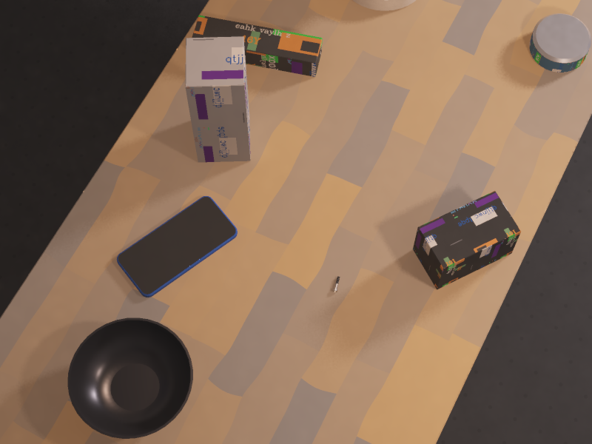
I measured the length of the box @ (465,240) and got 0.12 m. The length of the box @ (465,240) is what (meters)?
Based on your figure, 0.12 m.
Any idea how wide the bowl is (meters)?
0.14 m
